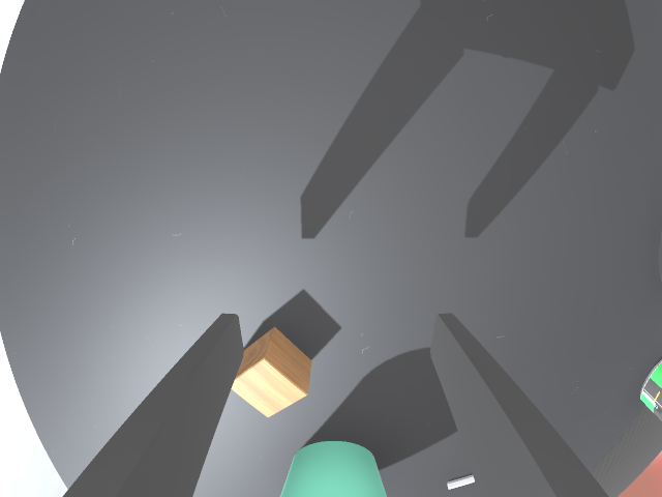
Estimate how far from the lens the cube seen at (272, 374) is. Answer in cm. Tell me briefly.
I'd estimate 12.1 centimeters.

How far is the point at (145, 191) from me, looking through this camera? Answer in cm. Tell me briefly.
12.5 centimeters from the camera.

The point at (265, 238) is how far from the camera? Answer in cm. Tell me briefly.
Depth: 13.1 centimeters.

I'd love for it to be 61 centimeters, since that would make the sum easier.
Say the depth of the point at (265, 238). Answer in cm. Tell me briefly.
Roughly 13.1 centimeters from the viewpoint.

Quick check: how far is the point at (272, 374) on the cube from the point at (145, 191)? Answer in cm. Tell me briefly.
Somewhere around 10.1 centimeters.

